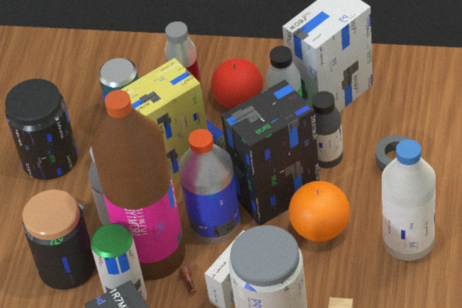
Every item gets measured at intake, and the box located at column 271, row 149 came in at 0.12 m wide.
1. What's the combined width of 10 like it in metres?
1.2 m
